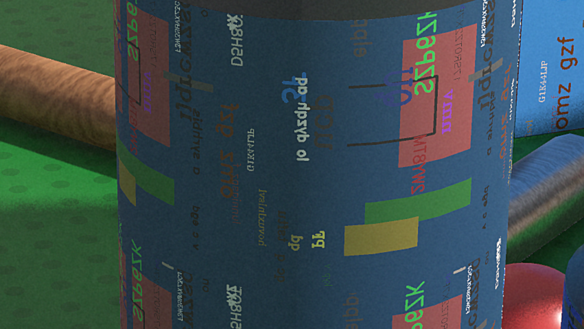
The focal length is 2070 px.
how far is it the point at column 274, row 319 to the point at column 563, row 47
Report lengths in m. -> 0.327 m
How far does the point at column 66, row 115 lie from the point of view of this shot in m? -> 0.722 m
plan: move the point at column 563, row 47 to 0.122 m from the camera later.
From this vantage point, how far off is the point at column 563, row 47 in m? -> 0.736 m
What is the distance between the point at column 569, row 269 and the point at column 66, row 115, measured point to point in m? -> 0.36 m
